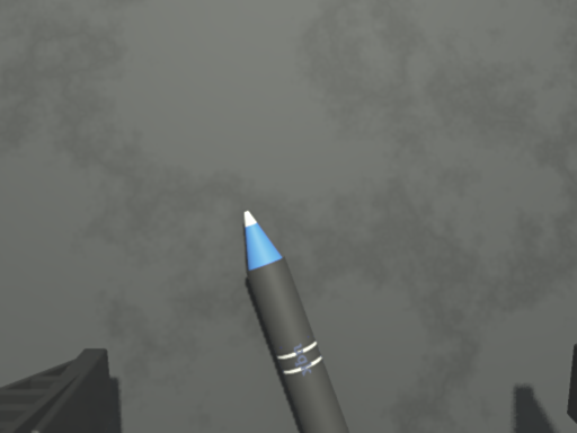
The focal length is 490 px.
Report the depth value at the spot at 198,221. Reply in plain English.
That's 5.2 inches.
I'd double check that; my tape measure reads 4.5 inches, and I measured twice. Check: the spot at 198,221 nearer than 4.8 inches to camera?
yes
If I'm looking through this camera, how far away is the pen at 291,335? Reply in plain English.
The camera is 4.1 inches from the pen at 291,335.
